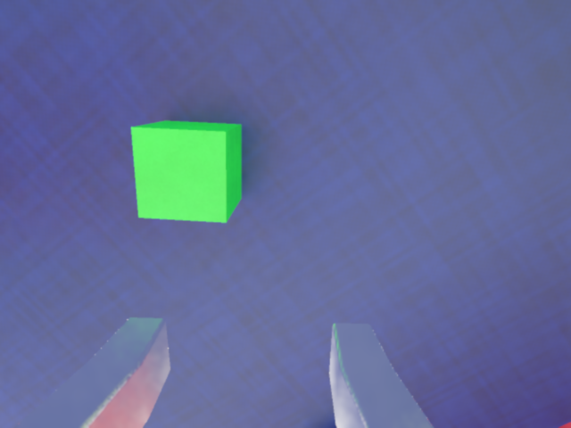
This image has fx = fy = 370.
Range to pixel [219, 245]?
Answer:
21.3 cm
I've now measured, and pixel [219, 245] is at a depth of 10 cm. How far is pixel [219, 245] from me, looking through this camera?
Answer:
10 cm
